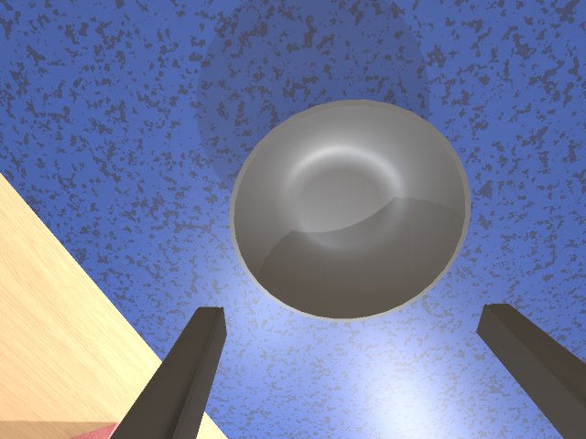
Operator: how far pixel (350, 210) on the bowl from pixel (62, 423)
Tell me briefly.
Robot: It comes to 1.853m.
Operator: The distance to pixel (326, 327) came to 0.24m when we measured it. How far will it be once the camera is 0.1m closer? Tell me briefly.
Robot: That would be 0.14m.
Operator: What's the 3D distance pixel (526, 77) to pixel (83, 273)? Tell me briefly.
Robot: I get 1.237m.
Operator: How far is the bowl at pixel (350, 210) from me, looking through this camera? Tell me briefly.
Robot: The camera is 0.196m from the bowl at pixel (350, 210).
